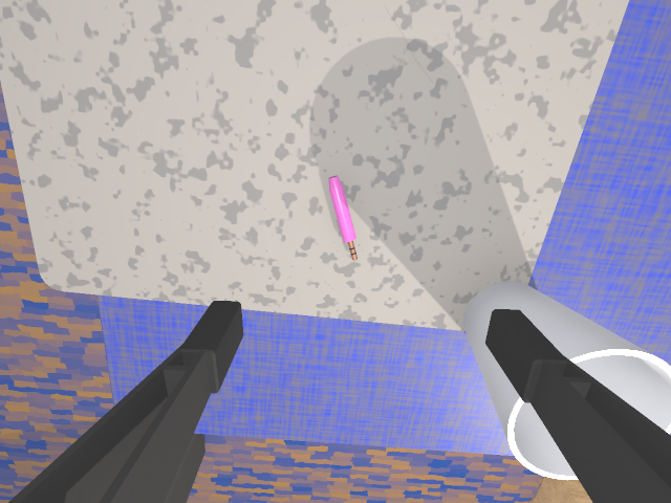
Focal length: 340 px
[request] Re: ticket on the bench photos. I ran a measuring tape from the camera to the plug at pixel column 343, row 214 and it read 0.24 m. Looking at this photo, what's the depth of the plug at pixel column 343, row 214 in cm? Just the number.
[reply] 24
